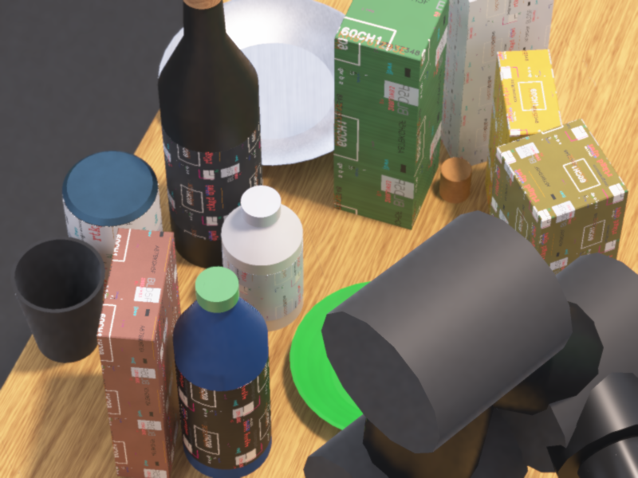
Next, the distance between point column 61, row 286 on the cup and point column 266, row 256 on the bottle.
Approximately 0.18 m.
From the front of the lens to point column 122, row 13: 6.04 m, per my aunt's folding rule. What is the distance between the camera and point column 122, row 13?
6.04 m.
